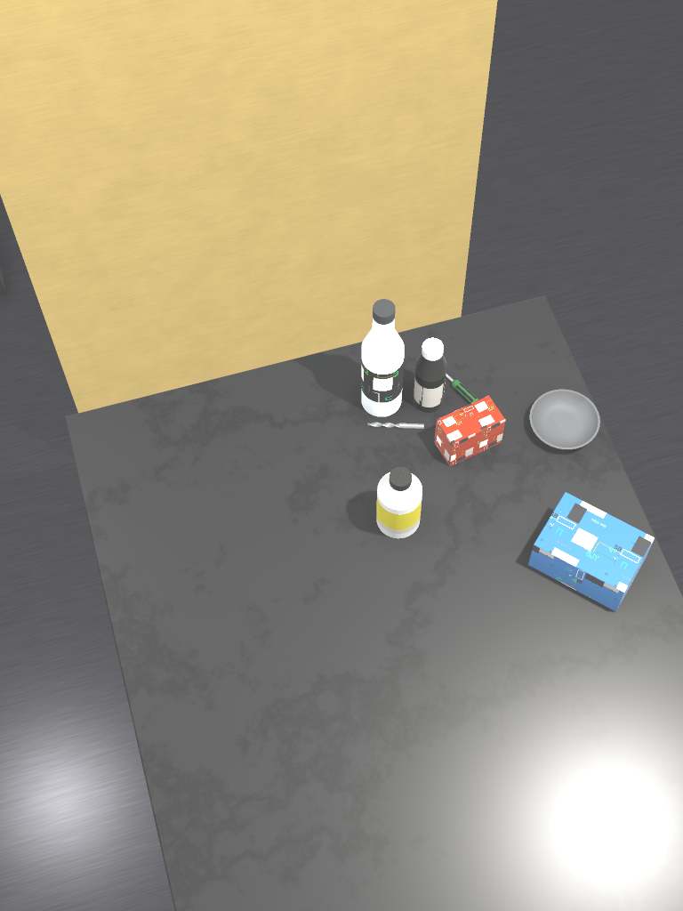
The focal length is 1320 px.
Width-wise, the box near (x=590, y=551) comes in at 0.14 m.
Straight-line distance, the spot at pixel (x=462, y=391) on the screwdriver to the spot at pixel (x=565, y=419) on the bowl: 0.16 m.
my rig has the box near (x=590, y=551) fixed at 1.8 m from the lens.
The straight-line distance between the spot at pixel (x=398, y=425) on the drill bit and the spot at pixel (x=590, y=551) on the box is 0.35 m.
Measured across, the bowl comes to 0.1 m.
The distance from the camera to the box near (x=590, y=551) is 1.8 m.
